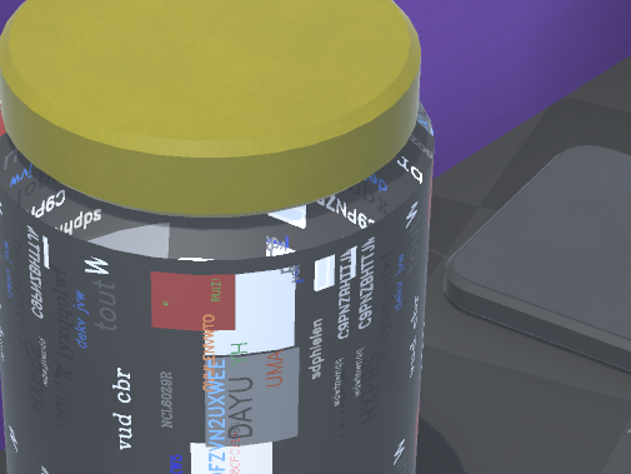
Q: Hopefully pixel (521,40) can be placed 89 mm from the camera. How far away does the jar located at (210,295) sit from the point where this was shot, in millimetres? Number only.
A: 409
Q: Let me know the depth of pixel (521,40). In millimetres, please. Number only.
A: 615
